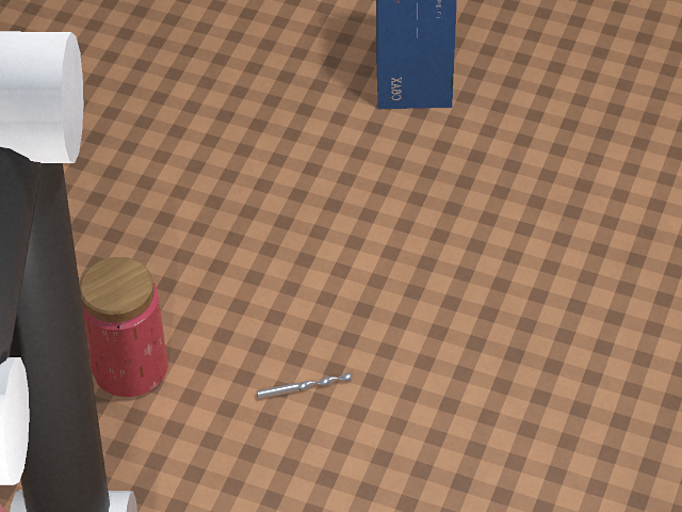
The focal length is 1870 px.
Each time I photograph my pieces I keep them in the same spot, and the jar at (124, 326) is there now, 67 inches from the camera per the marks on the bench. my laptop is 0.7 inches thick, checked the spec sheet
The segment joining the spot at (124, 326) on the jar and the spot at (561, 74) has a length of 24.6 inches.
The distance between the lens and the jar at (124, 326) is 67 inches.
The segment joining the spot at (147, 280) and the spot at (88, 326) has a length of 2.7 inches.
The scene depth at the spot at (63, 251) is 51.7 inches.
